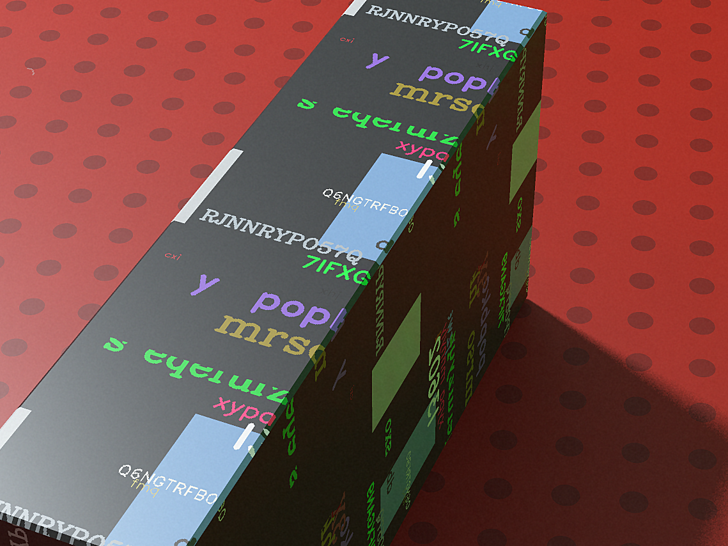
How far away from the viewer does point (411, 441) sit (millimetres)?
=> around 362 mm
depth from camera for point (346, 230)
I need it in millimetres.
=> around 317 mm
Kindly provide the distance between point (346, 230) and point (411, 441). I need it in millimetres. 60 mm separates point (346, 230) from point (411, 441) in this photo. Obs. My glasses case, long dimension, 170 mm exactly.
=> 60 mm
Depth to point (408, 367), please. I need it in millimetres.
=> around 327 mm
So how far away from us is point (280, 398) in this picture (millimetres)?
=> around 269 mm
